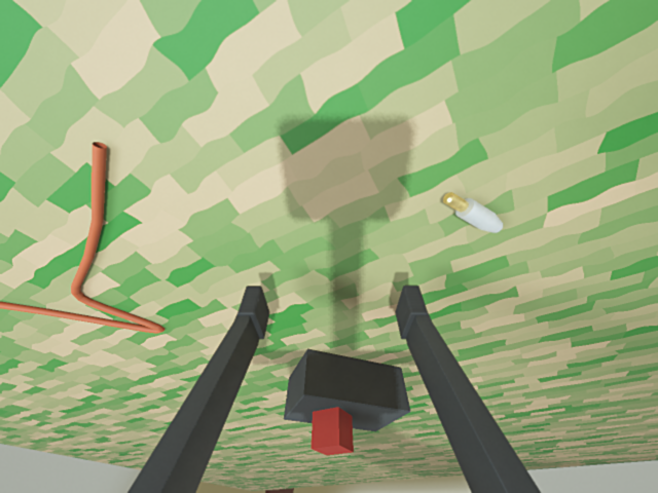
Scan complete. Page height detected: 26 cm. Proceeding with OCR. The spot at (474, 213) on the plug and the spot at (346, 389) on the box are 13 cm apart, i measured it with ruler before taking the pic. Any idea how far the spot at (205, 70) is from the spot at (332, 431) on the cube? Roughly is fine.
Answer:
about 18 cm
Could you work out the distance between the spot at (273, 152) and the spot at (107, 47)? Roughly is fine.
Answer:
about 5 cm
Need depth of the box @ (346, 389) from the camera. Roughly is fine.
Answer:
about 16 cm
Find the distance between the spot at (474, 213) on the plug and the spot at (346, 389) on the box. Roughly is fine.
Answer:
13 cm
